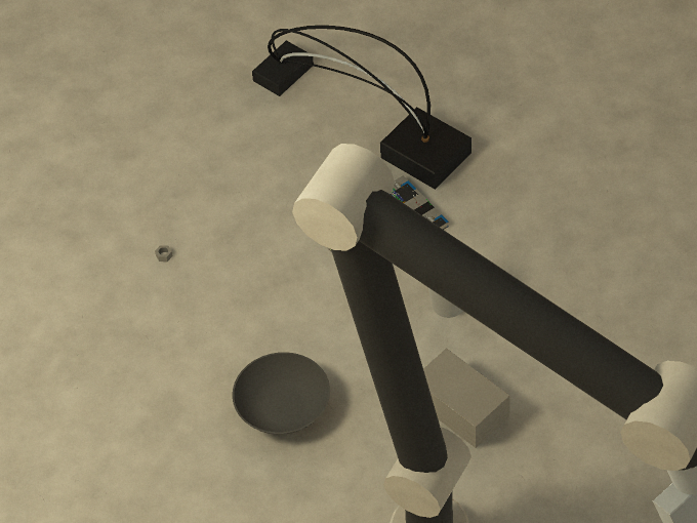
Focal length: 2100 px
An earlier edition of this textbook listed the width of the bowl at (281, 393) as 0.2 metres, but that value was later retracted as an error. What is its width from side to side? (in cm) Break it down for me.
Distance from the camera ≈ 344.8 cm
Opposite edges: (249, 424), (312, 361)
Span in pixels = √((312 − 249)² + (424 − 361)²) = 89 px
True span = distance from the camera × span in pixels / focal length = 344.8 × 89 / 2100 = 14.6 cm
